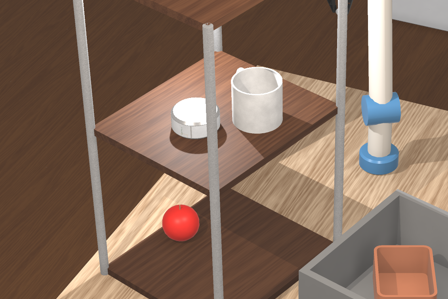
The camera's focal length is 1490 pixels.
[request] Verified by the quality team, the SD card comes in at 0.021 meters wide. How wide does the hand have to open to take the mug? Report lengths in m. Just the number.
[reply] 0.1
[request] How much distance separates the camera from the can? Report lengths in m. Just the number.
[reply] 2.6
